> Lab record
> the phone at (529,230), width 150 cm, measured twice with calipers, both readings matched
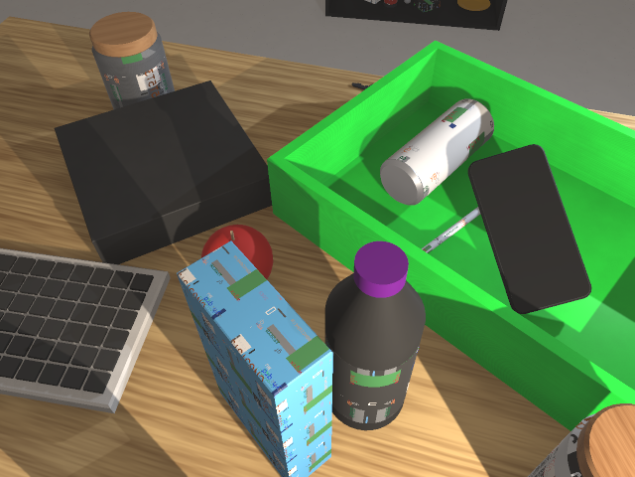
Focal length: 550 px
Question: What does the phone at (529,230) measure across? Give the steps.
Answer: 150 cm can't be right, so I'll go by the picture.
Depth ≈ 48.2 cm
Edge pixels: (490, 242), (567, 217)
Apparent span = √((567 - 490)² + (242 - 217)²) = 81 px
Physical span = depth × apparent span / focal length = 48.2 × 81 / 550 = 7.1 cm
